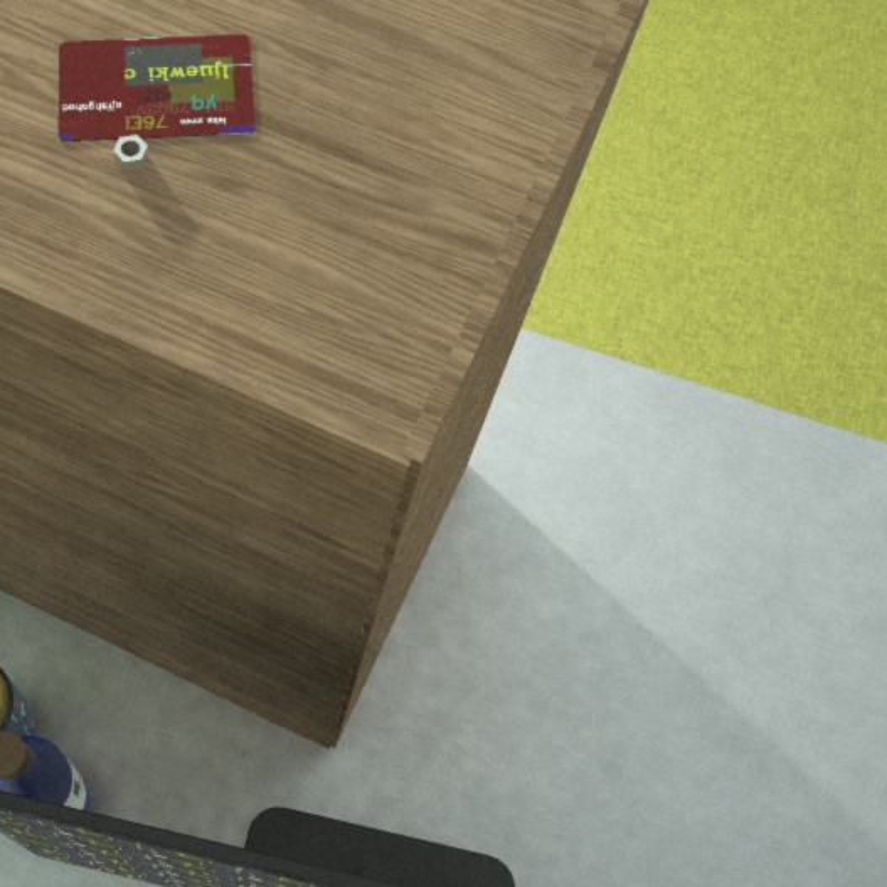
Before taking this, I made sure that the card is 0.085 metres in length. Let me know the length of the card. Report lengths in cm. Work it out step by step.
Physical size = 8.5 cm (from the question)
Answer: 8.5 cm
